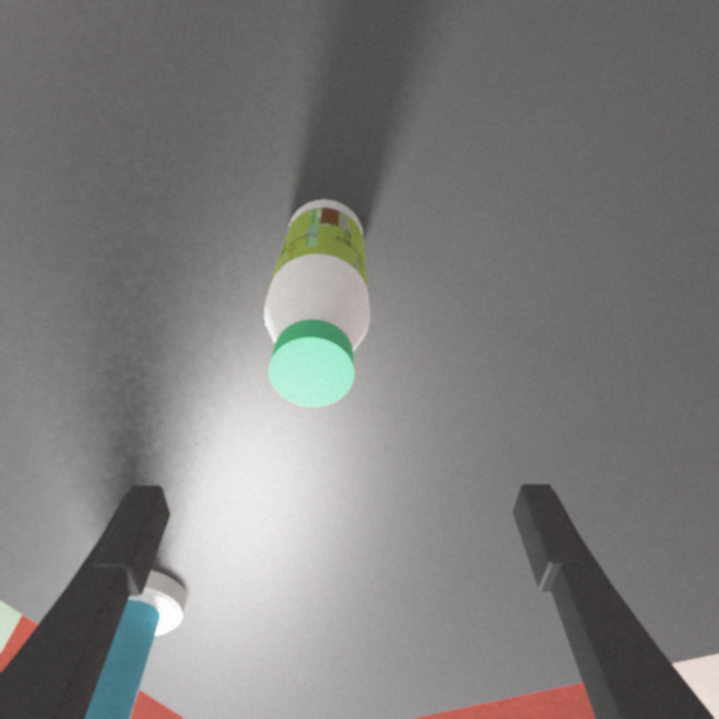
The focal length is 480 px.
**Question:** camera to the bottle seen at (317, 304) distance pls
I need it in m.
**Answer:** 0.183m

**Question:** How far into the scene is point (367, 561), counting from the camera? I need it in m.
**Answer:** 0.467m

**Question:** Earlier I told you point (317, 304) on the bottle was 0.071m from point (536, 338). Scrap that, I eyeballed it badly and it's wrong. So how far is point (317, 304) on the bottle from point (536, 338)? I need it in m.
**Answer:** 0.202m

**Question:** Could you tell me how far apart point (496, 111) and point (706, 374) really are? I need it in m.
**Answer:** 0.249m

